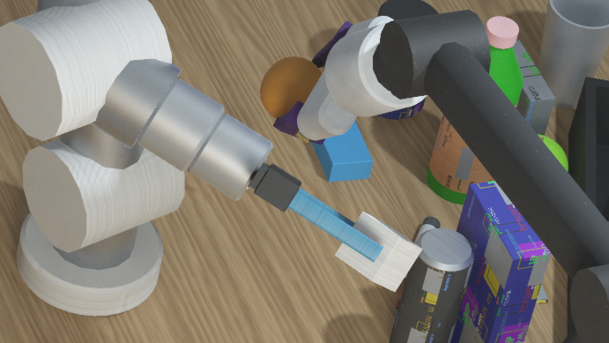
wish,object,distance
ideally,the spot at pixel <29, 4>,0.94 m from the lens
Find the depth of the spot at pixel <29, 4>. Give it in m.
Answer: 3.55
